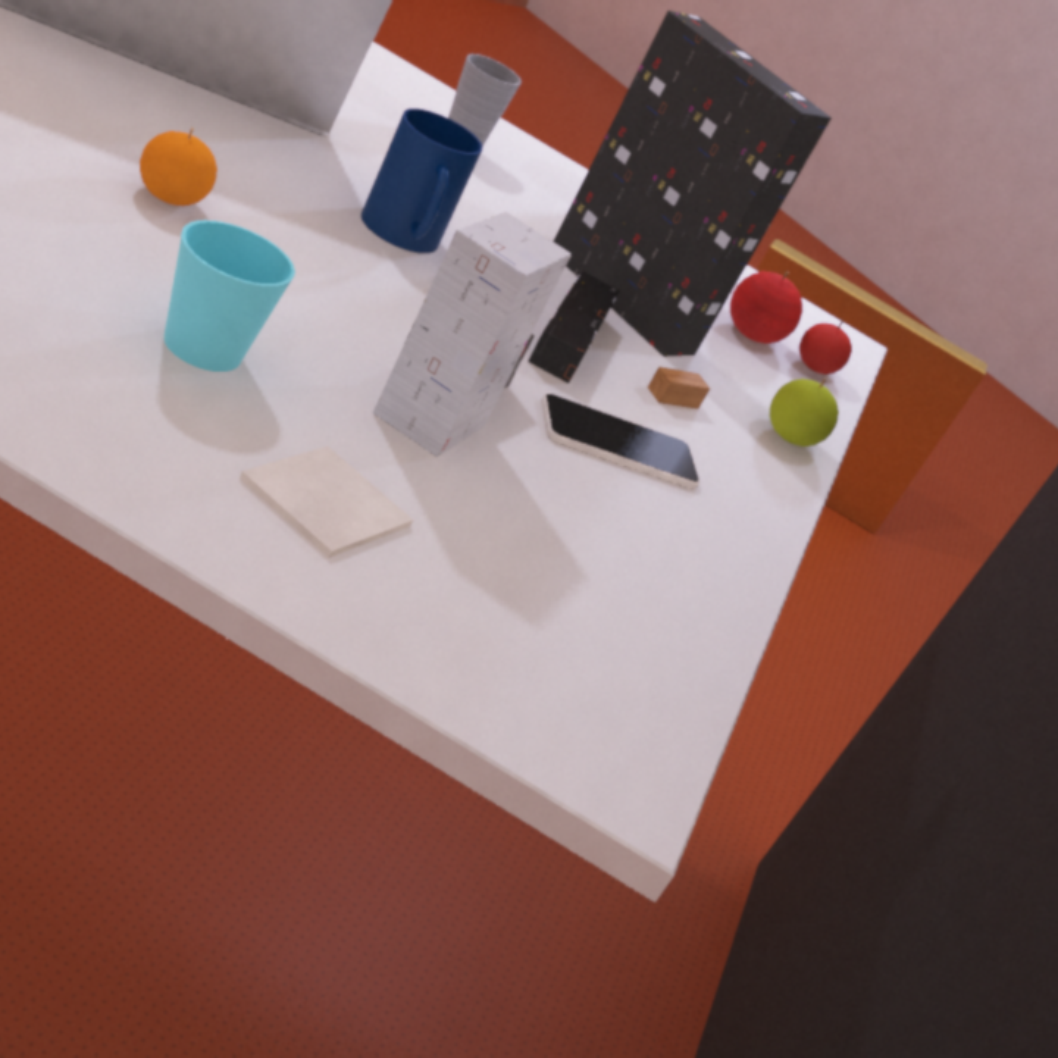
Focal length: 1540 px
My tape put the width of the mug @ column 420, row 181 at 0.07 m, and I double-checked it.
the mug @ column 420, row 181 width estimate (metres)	0.07
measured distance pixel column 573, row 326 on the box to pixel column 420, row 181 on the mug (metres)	0.18
